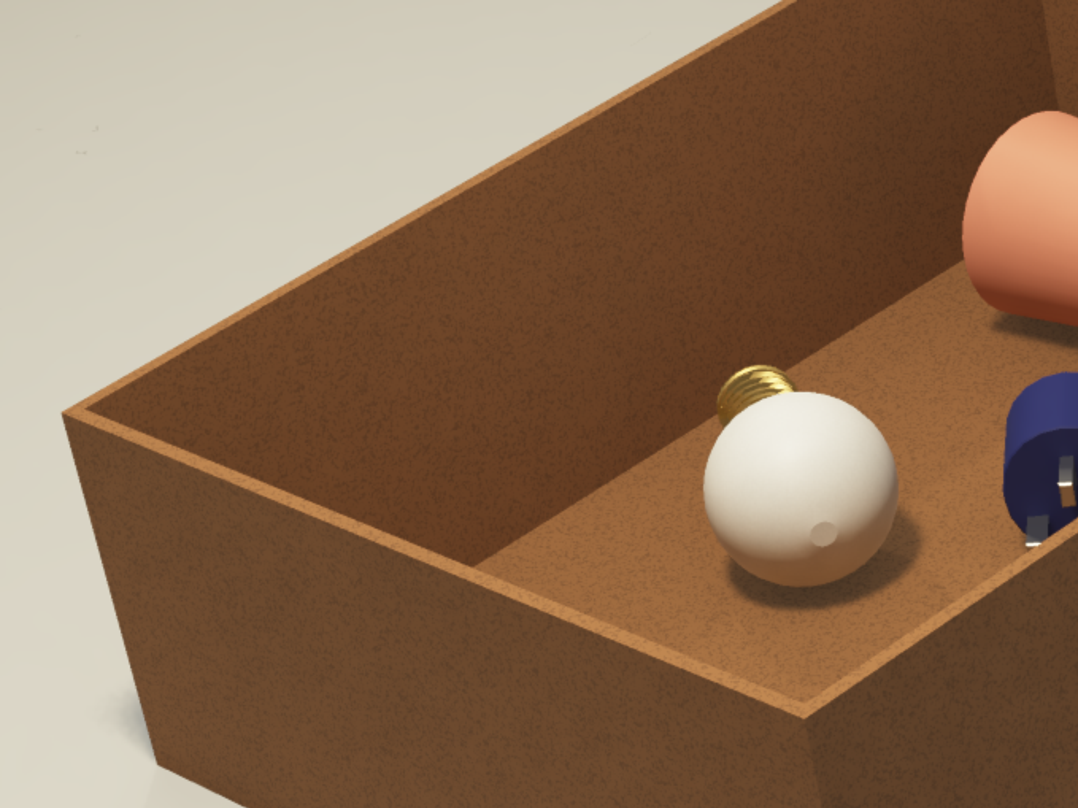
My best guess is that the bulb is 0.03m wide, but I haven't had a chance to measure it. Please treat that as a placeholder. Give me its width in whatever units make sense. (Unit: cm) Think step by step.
Distance ≈ 144.7 cm
Edges: (715, 447), (888, 531)
Size in the image = √((888 − 715)² + (531 − 447)²) = 192 px
Focal length ≈ 4960 px
Real size = distance × size in the image / focal length = 144.7 × 192 / 4960 = 5.6 cm
